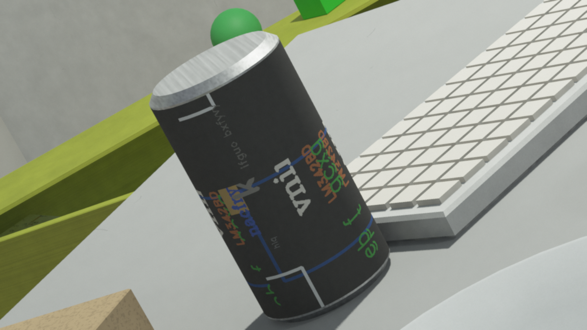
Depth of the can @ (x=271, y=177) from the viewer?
About 32.9 in.
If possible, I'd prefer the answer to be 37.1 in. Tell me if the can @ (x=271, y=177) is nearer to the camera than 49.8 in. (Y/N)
Y.
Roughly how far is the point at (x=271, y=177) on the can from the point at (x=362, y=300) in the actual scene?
About 2.8 in.
